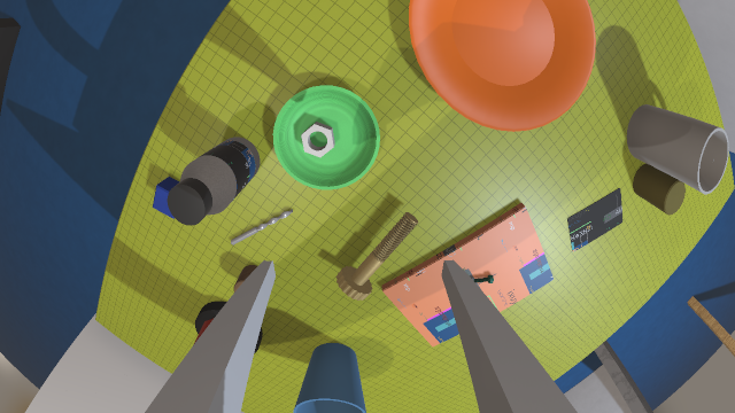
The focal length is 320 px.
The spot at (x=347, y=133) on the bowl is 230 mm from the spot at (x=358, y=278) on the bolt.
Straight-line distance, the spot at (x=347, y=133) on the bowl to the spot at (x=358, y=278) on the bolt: 230 mm.
